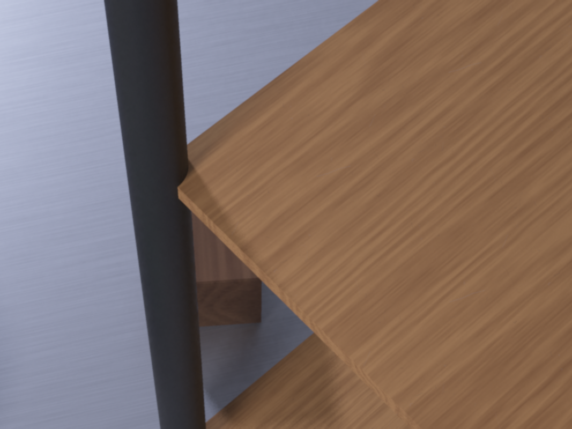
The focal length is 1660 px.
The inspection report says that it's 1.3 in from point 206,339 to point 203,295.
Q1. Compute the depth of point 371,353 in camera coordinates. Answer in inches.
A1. 19.3 in.

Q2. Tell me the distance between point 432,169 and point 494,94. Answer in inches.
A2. 1.4 in.

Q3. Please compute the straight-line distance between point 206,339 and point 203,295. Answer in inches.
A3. 1.3 in.

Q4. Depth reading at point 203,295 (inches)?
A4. 28.7 in.

